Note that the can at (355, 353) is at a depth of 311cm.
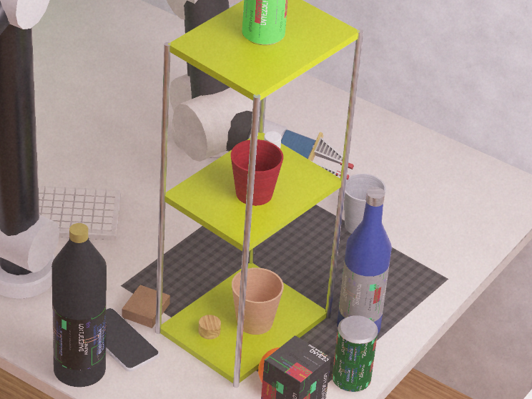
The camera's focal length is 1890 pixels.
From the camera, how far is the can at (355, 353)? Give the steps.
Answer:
Depth = 311.0 cm (from the question)
So the depth is 311.0 cm.
